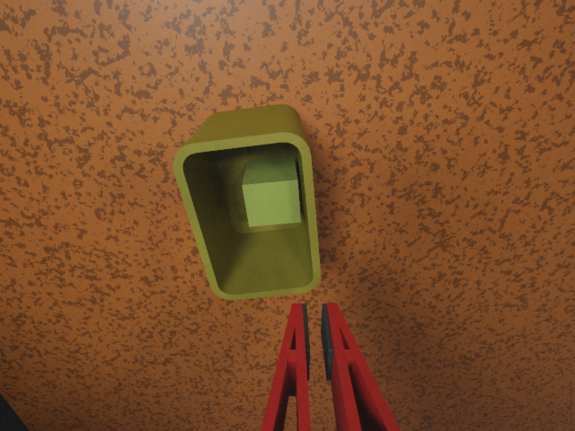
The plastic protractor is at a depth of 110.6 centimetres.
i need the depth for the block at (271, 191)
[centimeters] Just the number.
18.9
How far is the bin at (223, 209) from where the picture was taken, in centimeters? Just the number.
22.5
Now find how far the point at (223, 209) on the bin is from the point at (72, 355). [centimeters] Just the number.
25.4
